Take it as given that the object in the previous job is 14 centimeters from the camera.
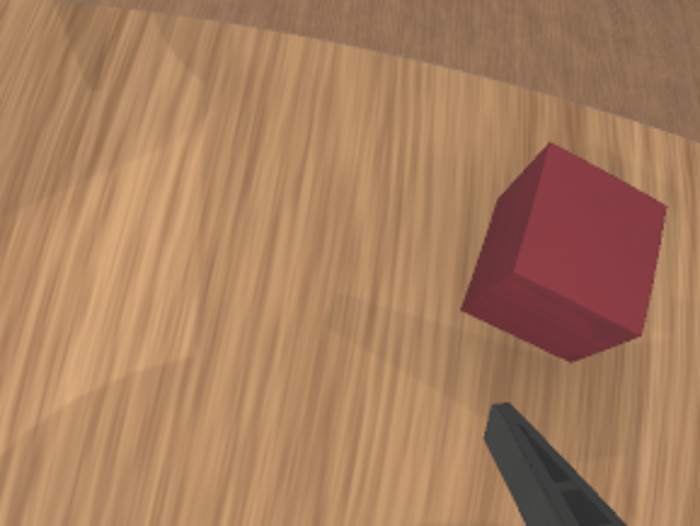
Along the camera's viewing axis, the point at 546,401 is 18.1 centimeters out.
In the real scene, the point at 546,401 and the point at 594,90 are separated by 136.8 centimeters, point to point.
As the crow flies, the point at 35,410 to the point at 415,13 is 135.3 centimeters.
